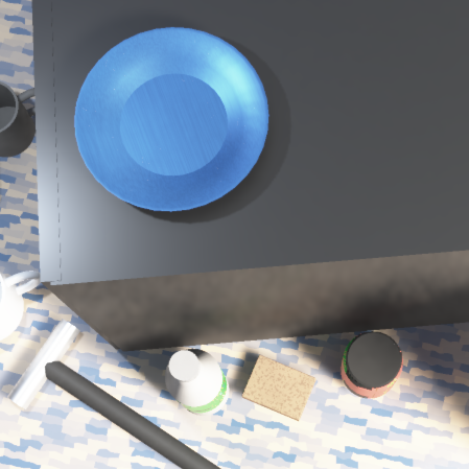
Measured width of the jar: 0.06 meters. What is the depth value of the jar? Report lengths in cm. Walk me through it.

Physical size = 6.0 cm (from the question)
Edges: (345, 352), (397, 378)
Size in pixels = sqrt((397 - 345)**2 + (378 - 352)**2) = 58 px
Focal length ~ 1160 px
Distance from the camera = focal length * physical size / size in pixels = 1160 * 6.0 / 58 = 120.0 cm
